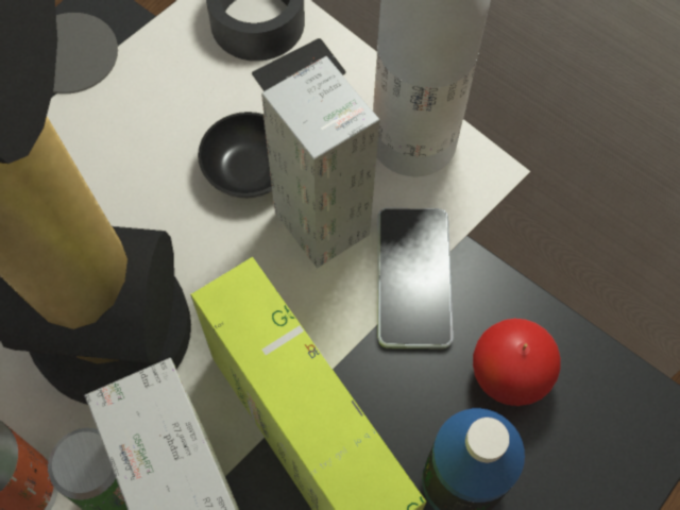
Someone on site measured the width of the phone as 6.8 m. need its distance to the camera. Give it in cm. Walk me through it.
6.8 m can't be right, so I'll go by the picture.
Physical span: about 6.8 cm
Edges: (377, 278), (449, 277)
Span in pixels = sqrt((449 - 377)^2 + (278 - 277)^2) = 72 px
Focal length: about 970 px
Depth = focal length * physical span / span in pixels = 970 * 6.8 / 72 = 91.6 cm
